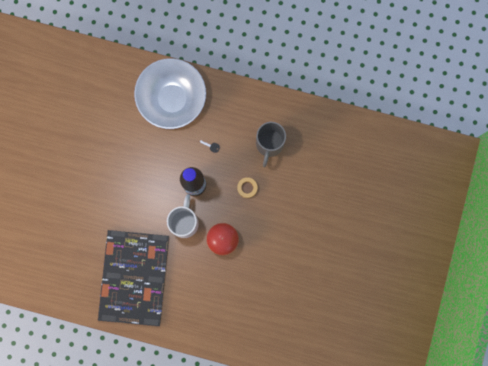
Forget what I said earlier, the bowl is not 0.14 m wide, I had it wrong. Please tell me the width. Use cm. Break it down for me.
Distance from the camera ≈ 226.7 cm
Opposite edges: (145, 68), (194, 117)
Size in the image = sqrt((194 - 145)^2 + (117 - 68)^2) = 69 px
Focal length ≈ 870 px
Physical size = distance from the camera * size in the image / focal length = 226.7 * 69 / 870 = 18.0 cm
